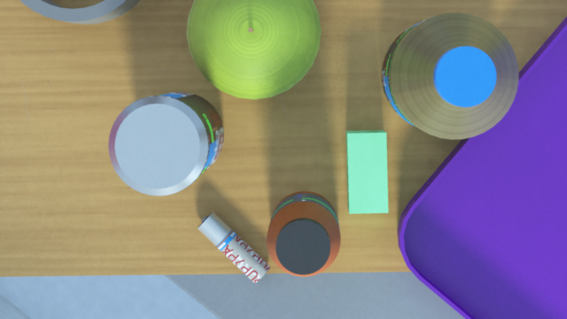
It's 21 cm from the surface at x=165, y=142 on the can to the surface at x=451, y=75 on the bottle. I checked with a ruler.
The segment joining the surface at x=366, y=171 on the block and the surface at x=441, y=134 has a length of 13 cm.
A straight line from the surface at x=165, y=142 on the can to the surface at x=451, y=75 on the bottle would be 21 cm long.
